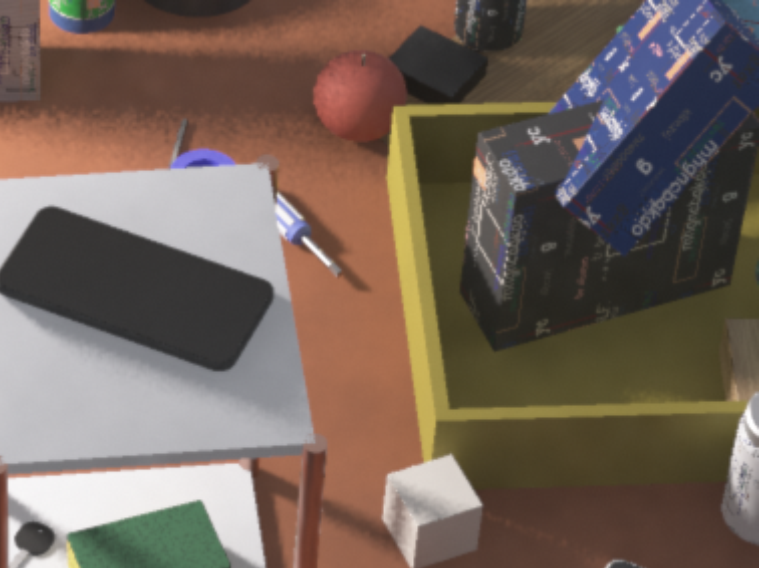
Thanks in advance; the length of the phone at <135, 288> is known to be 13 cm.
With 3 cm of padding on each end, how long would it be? 19 cm
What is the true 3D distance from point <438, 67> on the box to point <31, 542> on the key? approx. 44 cm
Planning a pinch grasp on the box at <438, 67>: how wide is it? approx. 5 cm
